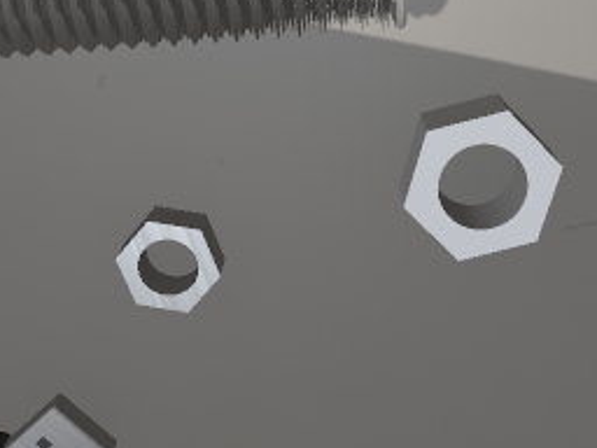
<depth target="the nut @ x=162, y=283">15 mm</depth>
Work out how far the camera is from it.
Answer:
I think there's been a mix-up: it looks like 15.1 cm, not 15 mm.
